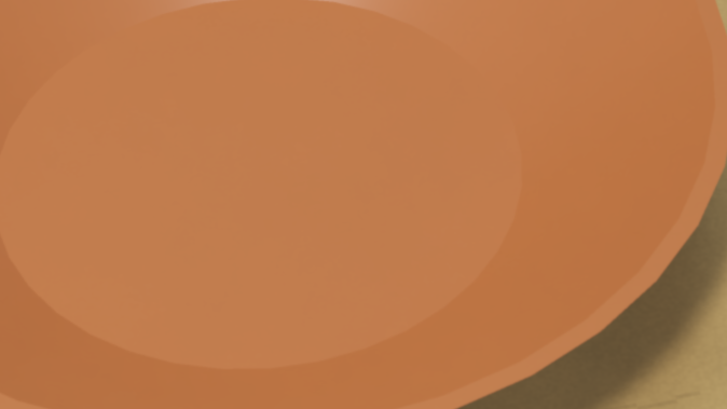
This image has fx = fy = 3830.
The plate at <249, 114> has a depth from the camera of 23.4 inches.
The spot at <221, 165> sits 23.1 inches from the camera.
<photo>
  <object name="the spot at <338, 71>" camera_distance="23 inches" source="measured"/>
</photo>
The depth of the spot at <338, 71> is 23 inches.
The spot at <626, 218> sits 21.4 inches from the camera.
